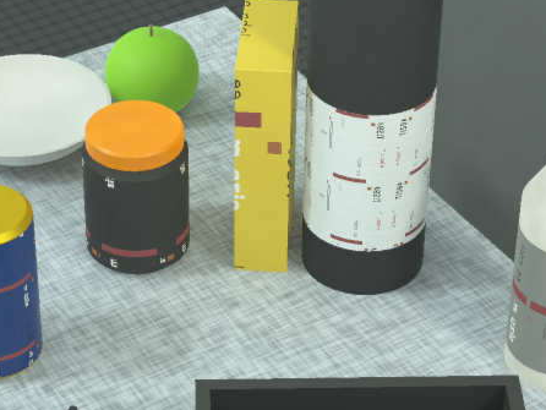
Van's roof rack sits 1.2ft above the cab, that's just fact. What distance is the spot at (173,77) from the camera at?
5.1ft

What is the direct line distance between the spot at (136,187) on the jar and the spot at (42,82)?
0.8ft

